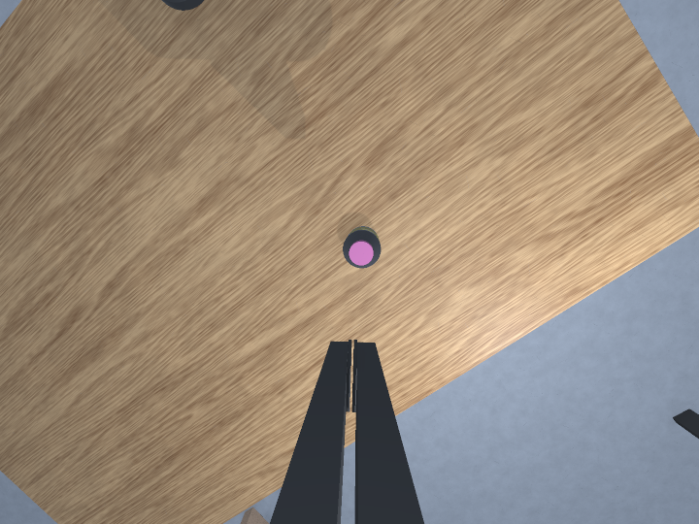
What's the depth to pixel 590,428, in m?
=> about 1.468 metres
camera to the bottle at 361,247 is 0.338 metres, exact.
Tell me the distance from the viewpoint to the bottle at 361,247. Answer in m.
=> 0.338 metres
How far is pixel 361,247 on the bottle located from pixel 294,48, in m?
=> about 0.29 metres
